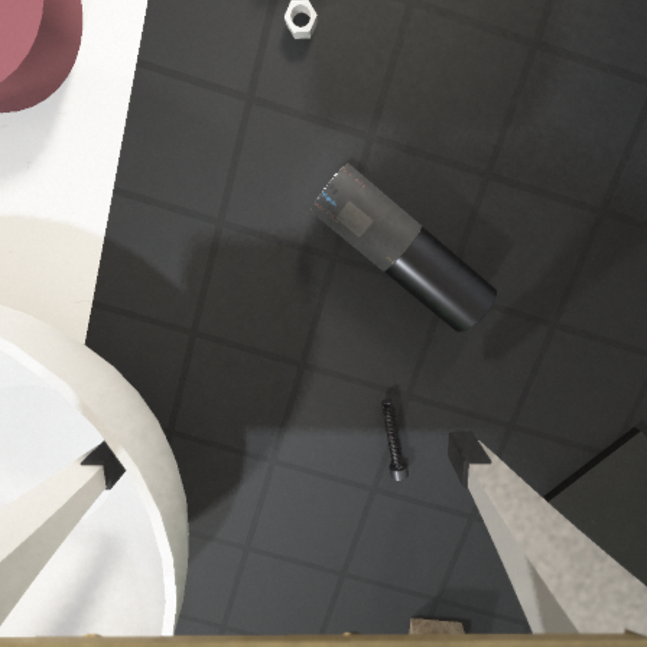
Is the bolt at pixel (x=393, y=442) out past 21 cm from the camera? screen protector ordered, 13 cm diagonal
No.
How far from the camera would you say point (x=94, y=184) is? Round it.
About 15 cm.
